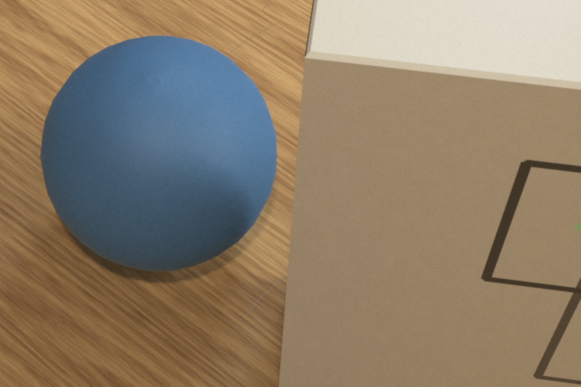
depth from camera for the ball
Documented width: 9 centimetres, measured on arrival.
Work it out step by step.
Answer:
Physical size ≈ 9.0 cm (from the question)
Edge pixels: (40, 153), (276, 153)
Size in pixels = 276 - 40 = 236 px
Focal length ≈ 1220 px
Distance = focal length · physical size / size in pixels = 1220 · 9.0 / 236 = 46.5 cm
